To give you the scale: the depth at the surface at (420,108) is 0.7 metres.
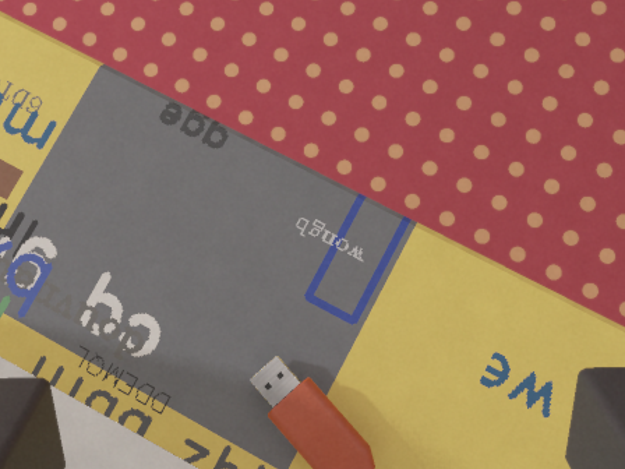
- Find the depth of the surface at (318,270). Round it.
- Depth: 0.2 metres.
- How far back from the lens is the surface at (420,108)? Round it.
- Depth: 0.7 metres.
